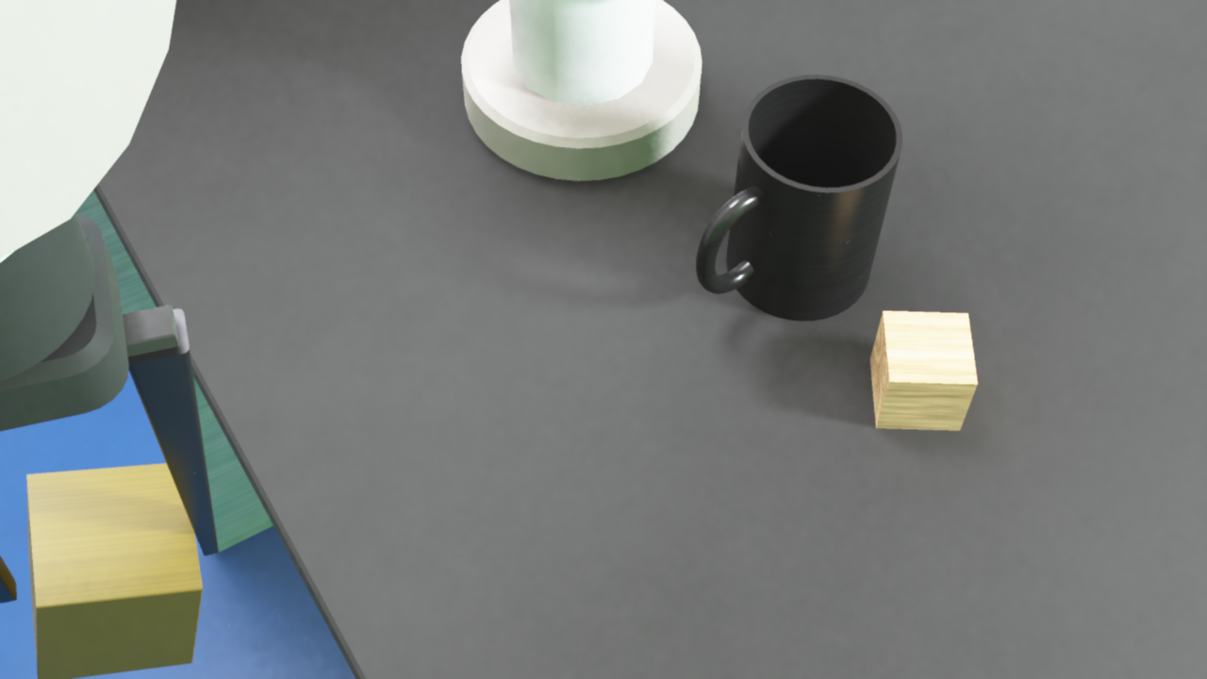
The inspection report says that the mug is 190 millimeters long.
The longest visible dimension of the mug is 190 millimeters.
